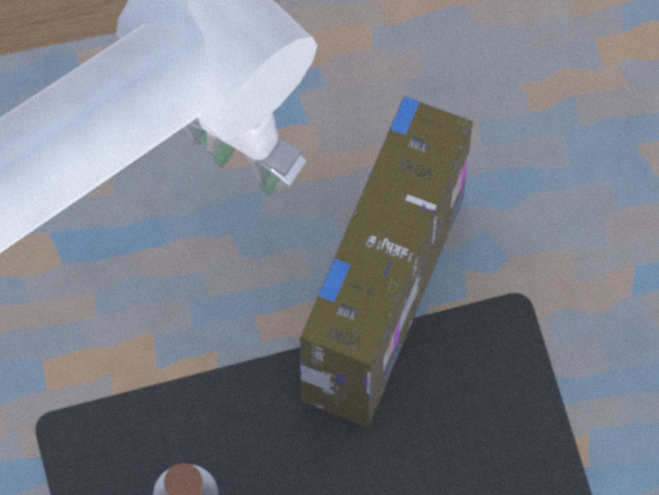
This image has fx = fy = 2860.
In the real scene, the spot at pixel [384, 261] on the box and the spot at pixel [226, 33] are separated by 0.4 m, point to point.
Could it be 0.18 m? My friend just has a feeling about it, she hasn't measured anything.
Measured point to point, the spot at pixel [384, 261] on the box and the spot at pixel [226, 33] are 0.4 m apart.
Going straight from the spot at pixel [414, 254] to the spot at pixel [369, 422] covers 0.19 m.
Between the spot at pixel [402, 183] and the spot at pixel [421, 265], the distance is 0.08 m.
